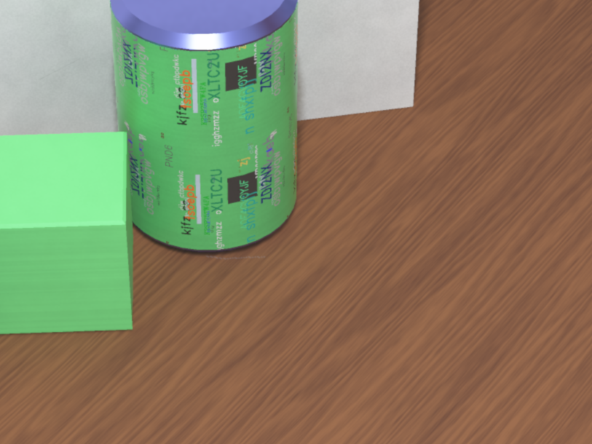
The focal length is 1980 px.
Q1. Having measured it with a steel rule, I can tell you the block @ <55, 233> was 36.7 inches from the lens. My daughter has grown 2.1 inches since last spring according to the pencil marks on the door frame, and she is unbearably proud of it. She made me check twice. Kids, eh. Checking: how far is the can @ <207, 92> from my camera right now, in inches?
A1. approx. 37.4 inches

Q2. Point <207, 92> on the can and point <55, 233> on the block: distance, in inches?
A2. approx. 3.9 inches

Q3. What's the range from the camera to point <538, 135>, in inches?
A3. approx. 43.2 inches

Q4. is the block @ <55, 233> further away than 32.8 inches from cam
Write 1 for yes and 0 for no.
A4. 1

